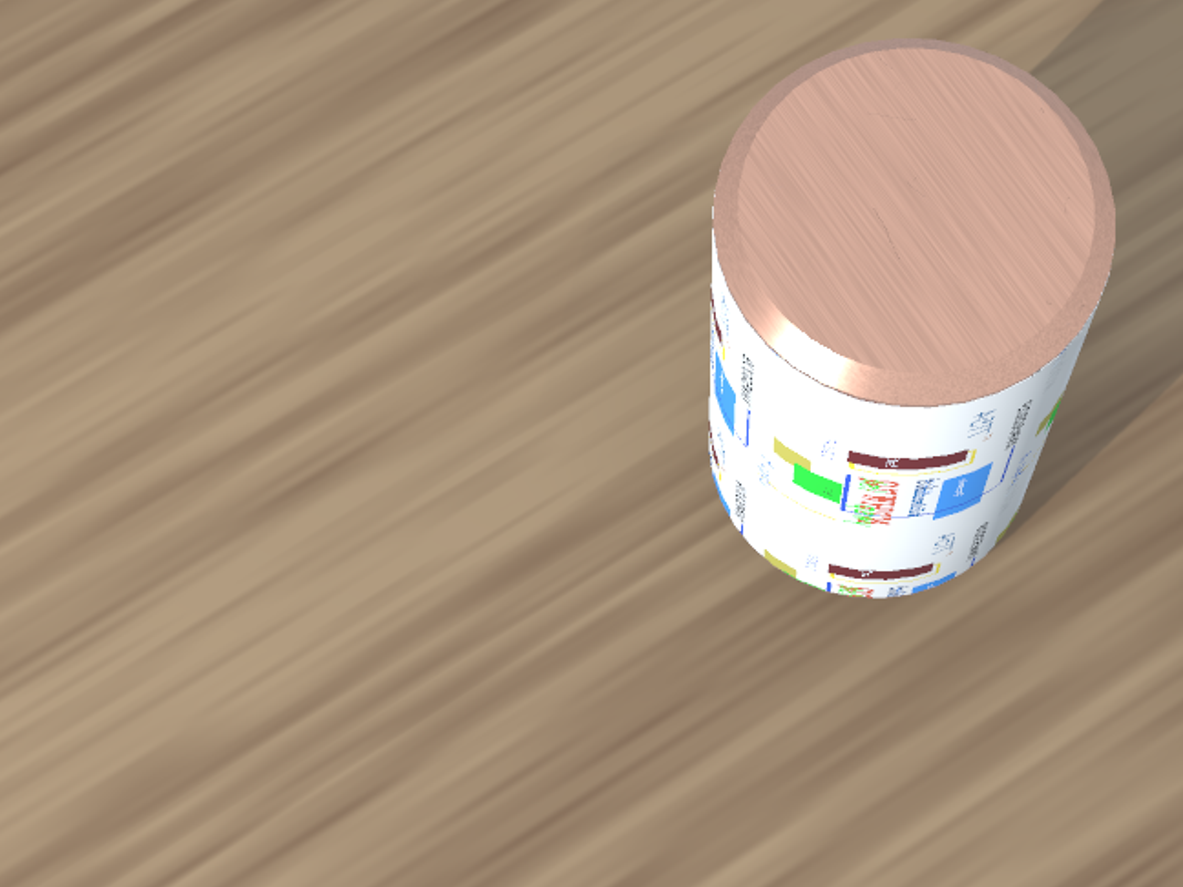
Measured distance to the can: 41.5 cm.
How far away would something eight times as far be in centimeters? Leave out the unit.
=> 332
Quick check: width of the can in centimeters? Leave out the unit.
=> 6.4
